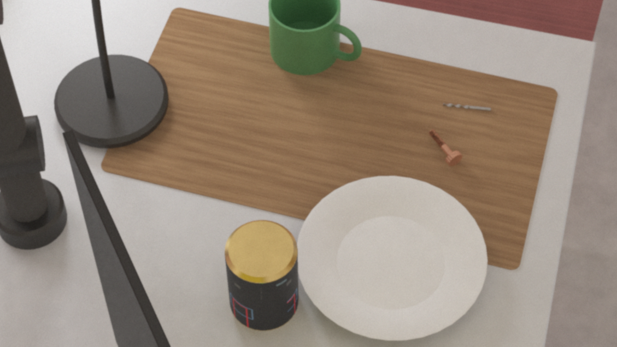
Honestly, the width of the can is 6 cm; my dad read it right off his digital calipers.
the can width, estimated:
6 cm
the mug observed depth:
137 cm
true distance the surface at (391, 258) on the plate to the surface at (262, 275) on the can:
16 cm
